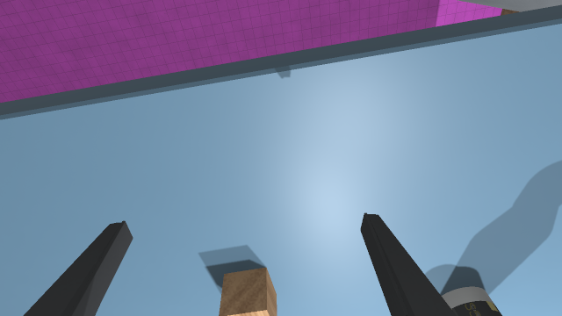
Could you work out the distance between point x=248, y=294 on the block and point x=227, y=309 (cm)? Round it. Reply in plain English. About 2 cm apart.
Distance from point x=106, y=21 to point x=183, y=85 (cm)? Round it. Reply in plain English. They're about 83 cm apart.
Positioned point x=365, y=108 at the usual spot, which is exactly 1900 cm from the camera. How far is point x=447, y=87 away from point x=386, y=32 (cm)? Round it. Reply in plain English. Estimated: 78 cm.
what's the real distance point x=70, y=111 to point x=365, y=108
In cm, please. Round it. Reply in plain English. Looks like 17 cm.
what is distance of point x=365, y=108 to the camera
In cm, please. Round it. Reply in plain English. That 1900 cm doesn't fit this picture. I'd estimate 16 cm.
